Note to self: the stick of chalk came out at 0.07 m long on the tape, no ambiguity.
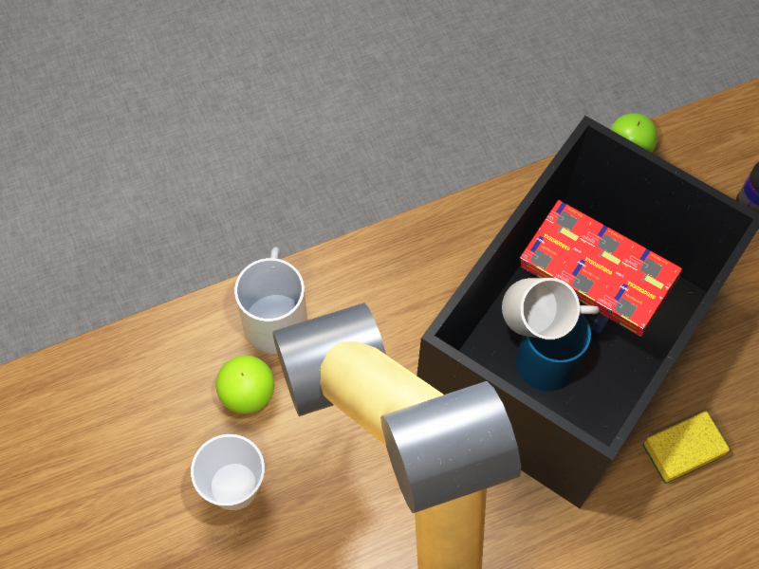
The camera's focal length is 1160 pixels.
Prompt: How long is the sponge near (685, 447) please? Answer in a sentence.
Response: My estimate is 0.1 m.

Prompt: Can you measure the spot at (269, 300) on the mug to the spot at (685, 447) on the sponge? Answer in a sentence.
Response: It comes to 0.59 m.

